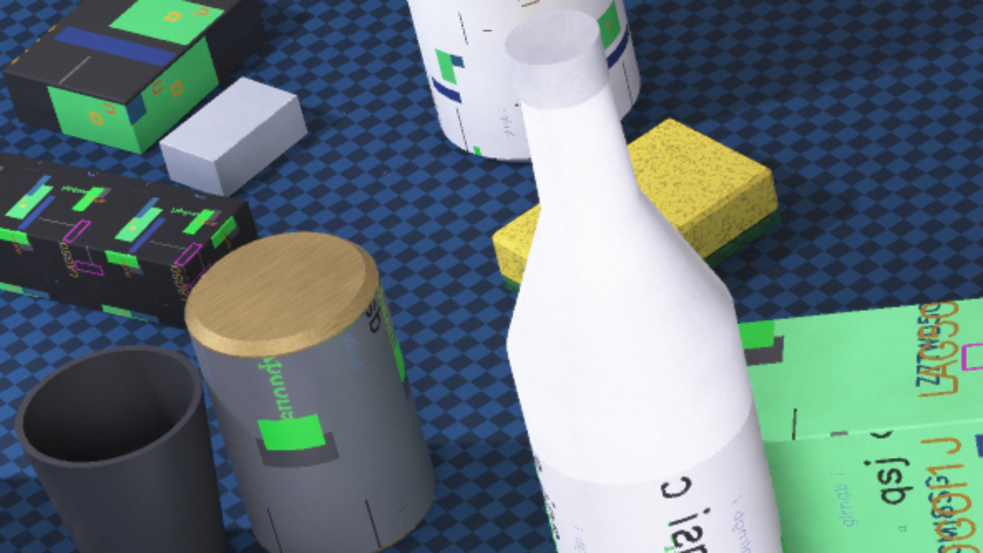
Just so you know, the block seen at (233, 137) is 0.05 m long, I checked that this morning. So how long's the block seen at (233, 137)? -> 0.05 m
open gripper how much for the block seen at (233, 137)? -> ~0.03 m
